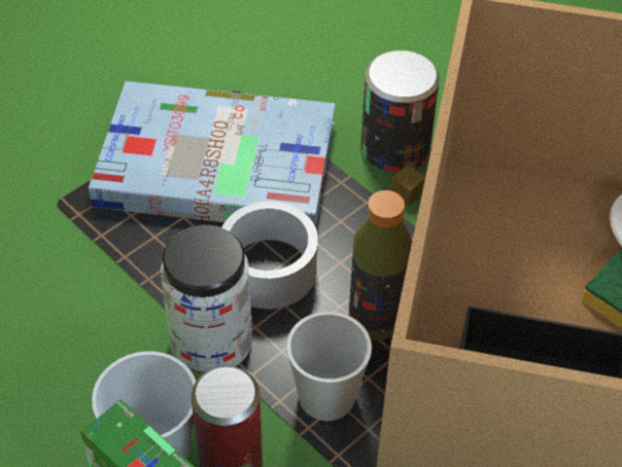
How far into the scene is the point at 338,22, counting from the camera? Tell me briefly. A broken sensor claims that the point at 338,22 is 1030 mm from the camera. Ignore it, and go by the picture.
That's 1376 mm.
